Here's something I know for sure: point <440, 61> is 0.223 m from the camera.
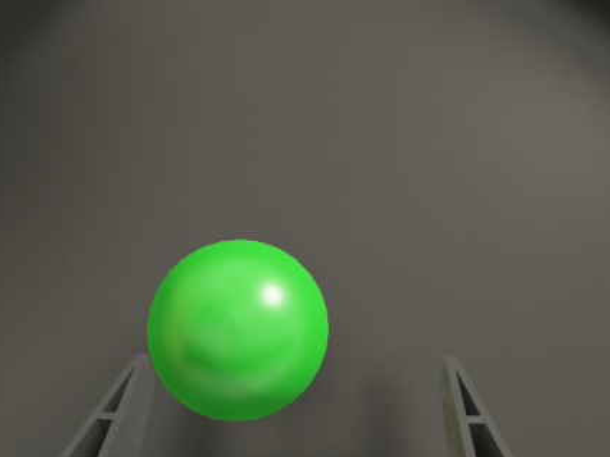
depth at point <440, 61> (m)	0.223
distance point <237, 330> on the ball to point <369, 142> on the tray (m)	0.091
